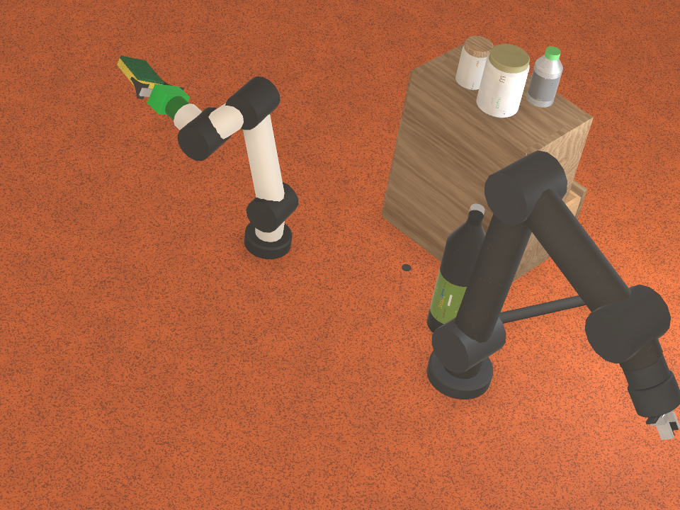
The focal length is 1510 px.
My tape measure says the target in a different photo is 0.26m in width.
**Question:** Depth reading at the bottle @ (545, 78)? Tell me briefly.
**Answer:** The z-distance from the camera to the bottle @ (545, 78) is 3.04m.

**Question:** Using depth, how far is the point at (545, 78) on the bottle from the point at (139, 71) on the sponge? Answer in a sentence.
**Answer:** The distance from the point at (545, 78) on the bottle to the point at (139, 71) on the sponge is 0.85m.

